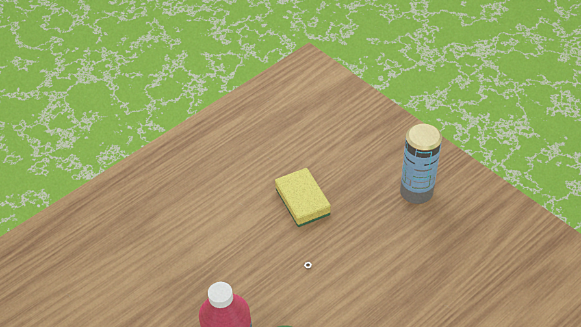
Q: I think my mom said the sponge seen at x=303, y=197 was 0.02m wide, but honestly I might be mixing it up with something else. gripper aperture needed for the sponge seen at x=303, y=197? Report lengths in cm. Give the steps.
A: Depth ≈ 128.7 cm
Opposite edges: (286, 207), (319, 187)
Size in pixels = √((319 - 286)² + (207 - 187)²) = 39 px
Focal length ≈ 820 px
Physical size = depth × size in pixels / focal length = 128.7 × 39 / 820 = 6.1 cm
